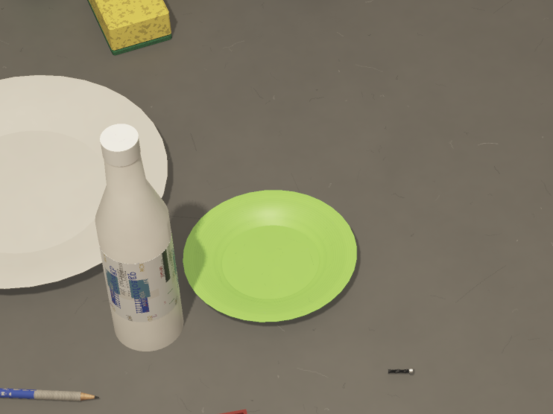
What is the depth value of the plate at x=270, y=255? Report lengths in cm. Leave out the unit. 178
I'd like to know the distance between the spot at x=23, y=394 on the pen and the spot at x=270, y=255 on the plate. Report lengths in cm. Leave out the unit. 25
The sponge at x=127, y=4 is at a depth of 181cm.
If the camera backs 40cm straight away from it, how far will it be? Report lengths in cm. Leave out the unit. 221
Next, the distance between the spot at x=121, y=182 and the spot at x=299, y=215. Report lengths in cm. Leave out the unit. 24
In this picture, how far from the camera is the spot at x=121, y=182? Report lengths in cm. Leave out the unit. 146
